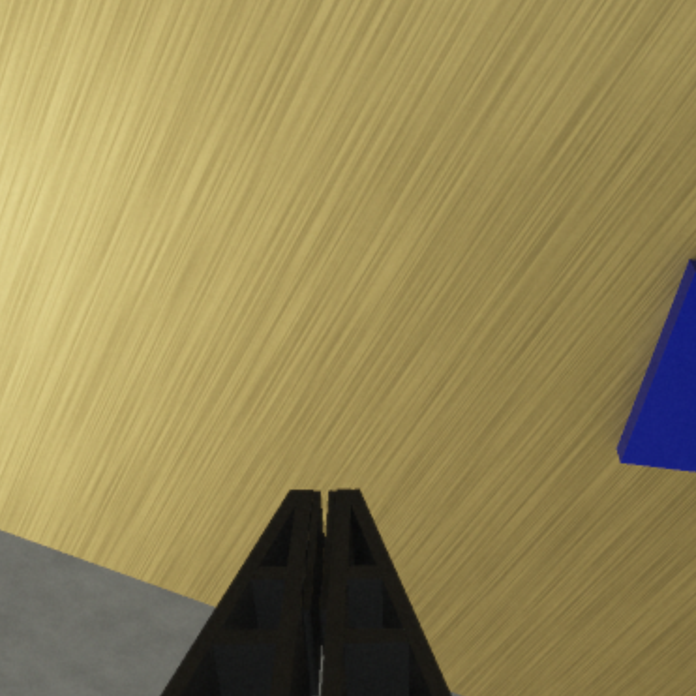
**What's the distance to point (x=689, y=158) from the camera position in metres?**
0.316 meters

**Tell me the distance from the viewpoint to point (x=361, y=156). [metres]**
0.32 meters

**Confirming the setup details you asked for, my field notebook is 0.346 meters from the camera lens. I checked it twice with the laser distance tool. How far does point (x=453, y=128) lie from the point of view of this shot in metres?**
0.314 meters

